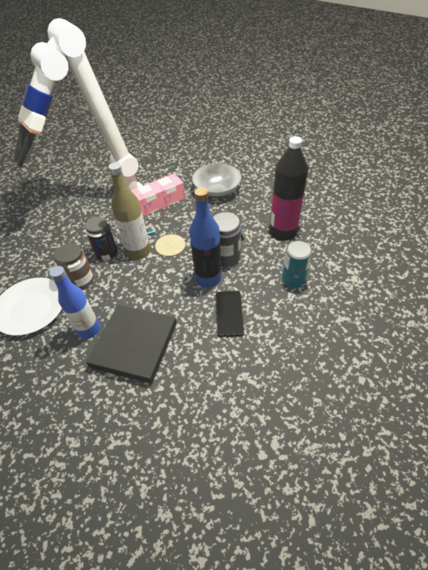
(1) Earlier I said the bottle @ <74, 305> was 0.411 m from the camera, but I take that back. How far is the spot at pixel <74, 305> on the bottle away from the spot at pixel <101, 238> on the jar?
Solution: 0.272 m
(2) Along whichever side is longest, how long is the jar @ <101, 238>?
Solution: 0.132 m
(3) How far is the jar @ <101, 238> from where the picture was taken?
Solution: 1.074 m
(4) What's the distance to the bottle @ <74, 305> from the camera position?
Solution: 0.869 m
